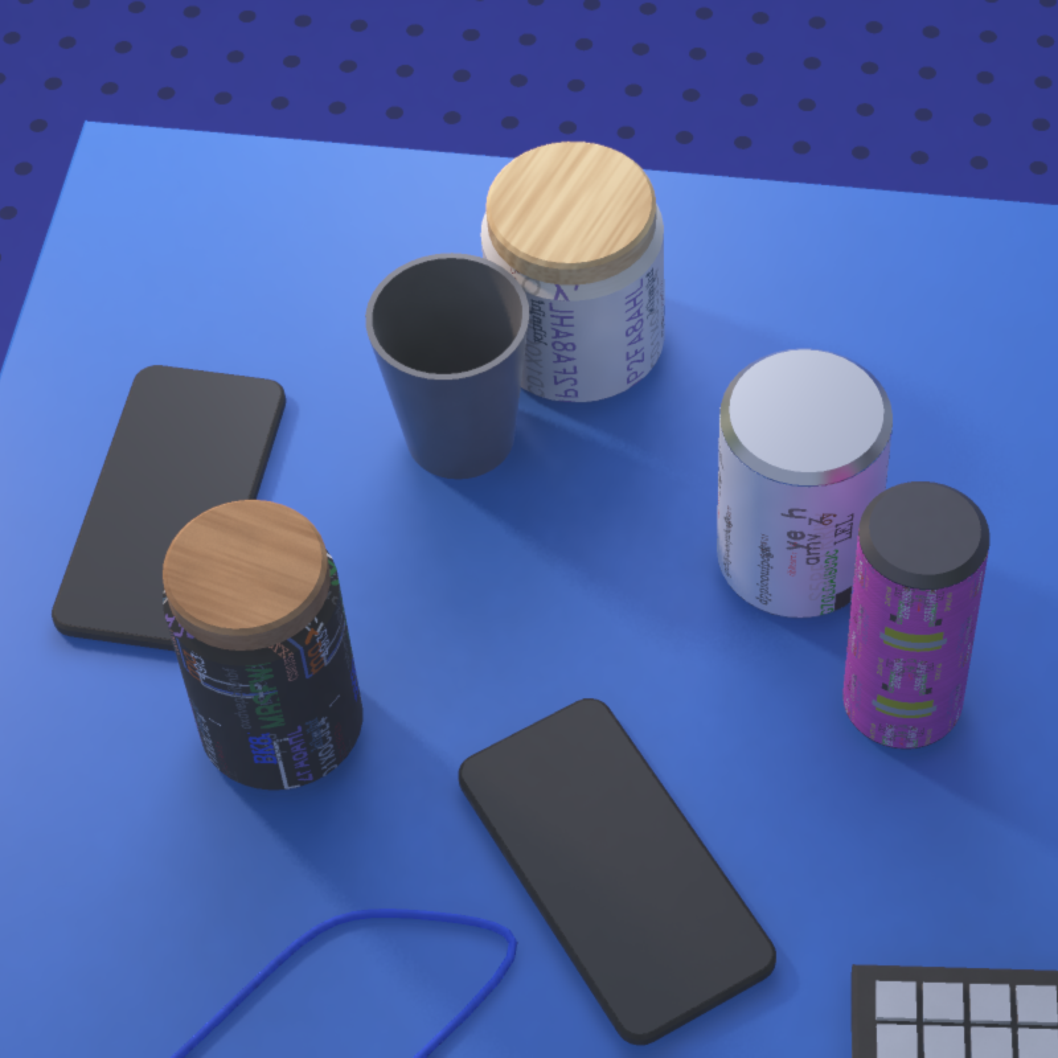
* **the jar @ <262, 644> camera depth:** 106.6 centimeters
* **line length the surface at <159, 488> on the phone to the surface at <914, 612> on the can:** 37.8 centimeters
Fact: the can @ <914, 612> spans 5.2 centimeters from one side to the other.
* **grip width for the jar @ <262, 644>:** 7 centimeters
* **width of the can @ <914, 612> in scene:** 5.2 centimeters
